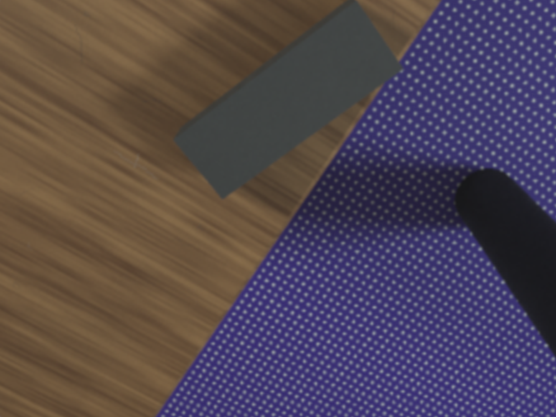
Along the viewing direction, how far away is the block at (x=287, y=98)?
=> 23.6 centimetres
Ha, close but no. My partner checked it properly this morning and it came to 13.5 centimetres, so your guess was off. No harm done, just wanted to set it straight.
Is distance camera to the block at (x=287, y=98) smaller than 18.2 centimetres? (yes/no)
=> yes
